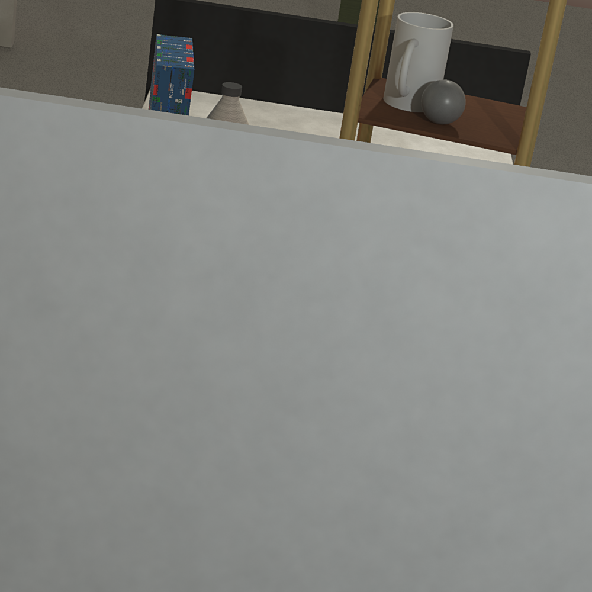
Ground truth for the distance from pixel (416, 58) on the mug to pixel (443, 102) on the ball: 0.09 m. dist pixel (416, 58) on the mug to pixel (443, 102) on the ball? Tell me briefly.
According to the information above, 0.09 m.
